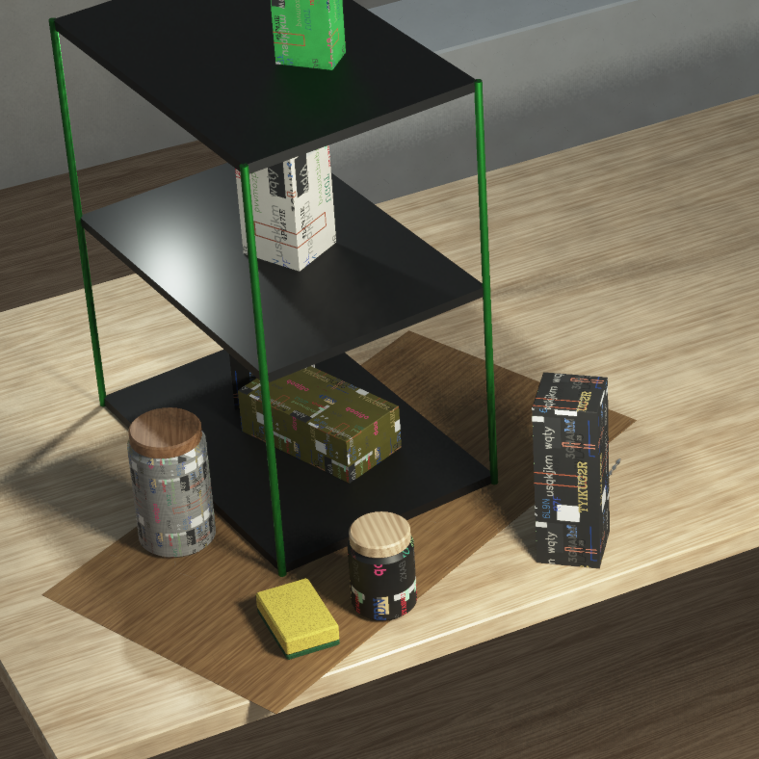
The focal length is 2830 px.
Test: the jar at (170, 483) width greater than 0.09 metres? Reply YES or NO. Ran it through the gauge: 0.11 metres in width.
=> YES
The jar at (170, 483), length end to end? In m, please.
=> About 0.21 metres
